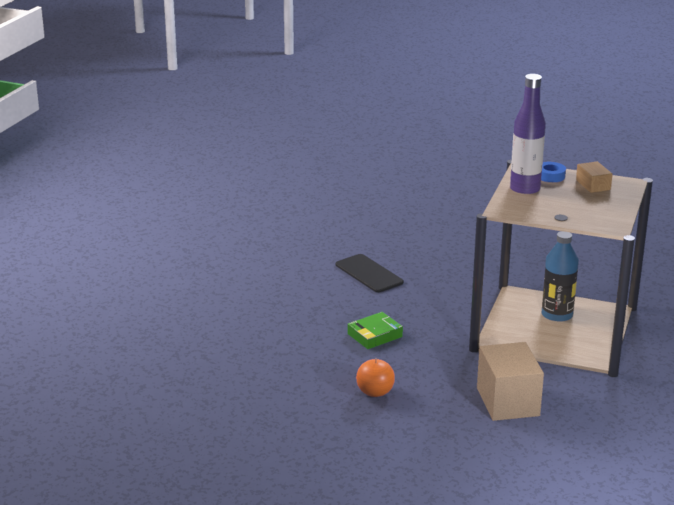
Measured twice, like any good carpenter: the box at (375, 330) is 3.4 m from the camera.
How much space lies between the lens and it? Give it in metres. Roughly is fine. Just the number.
3.4
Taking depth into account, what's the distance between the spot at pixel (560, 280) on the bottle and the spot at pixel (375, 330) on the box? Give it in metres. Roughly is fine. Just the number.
0.5
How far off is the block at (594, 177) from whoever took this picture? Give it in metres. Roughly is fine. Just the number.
3.3
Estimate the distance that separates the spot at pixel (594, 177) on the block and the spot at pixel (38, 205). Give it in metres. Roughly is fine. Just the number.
1.8
